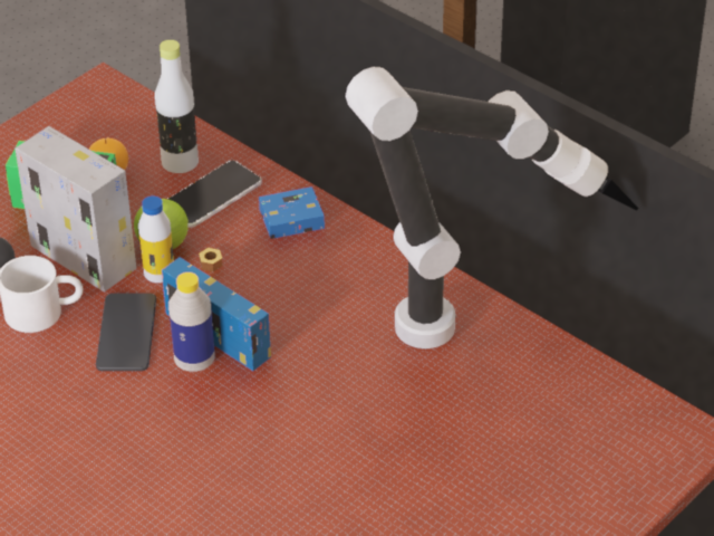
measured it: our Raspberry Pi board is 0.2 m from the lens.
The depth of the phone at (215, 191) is 3.1 m.
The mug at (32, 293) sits 2.8 m from the camera.
